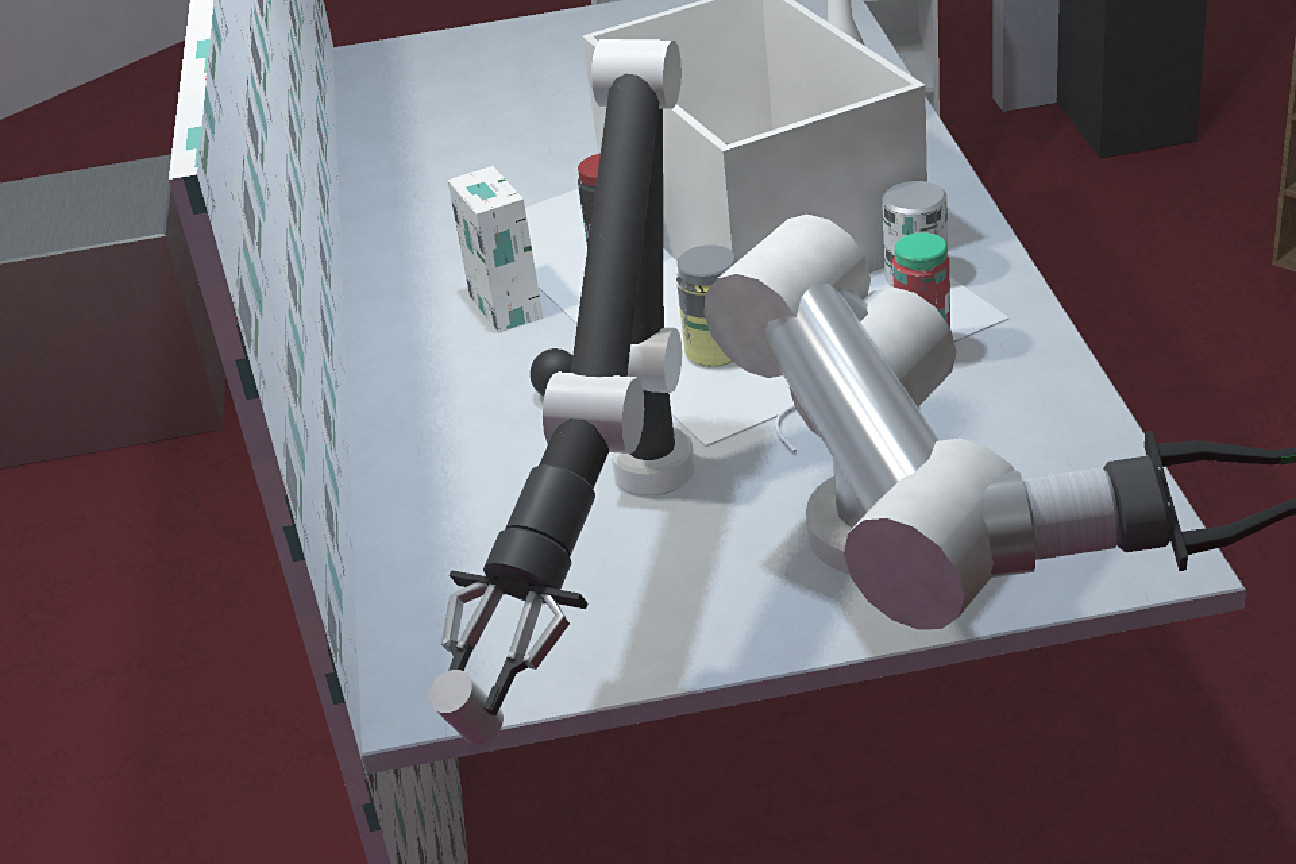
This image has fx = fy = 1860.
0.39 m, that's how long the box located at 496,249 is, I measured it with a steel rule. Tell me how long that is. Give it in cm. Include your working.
Real size ~ 39.0 cm (from the question)
There's nothing to calculate: the length is 39.0 cm.
